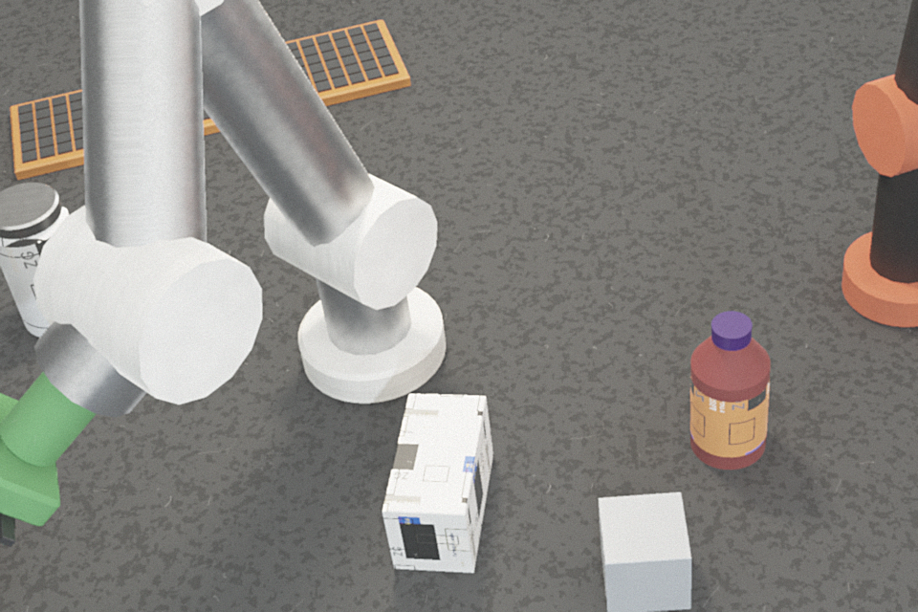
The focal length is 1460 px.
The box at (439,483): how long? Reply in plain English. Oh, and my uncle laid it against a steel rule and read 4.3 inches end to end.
The span of the box at (439,483) along its longest direction is 4.3 inches.
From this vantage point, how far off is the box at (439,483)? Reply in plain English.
The distance between the lens and the box at (439,483) is 34.2 inches.
